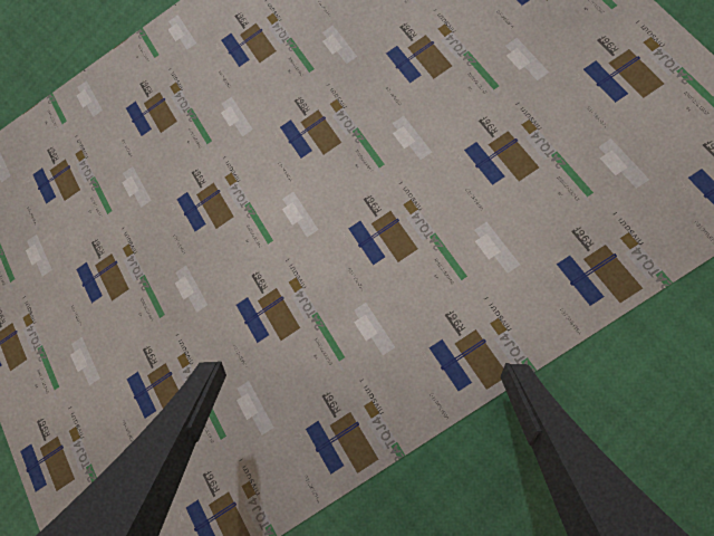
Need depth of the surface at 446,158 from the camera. Estimated at 0.117 m.
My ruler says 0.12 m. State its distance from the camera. Based on your figure, 0.12 m.
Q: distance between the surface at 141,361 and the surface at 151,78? I get 0.124 m.
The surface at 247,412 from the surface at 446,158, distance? Straight line: 0.121 m.
